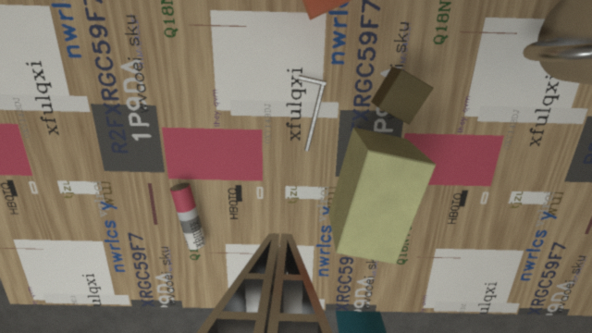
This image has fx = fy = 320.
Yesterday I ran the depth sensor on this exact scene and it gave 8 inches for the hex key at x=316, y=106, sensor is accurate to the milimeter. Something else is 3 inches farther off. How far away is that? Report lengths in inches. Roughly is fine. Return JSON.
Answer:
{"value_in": 11}
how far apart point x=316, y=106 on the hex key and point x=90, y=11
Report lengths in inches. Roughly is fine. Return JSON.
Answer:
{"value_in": 6}
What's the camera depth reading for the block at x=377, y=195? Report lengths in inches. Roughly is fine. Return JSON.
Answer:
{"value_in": 7}
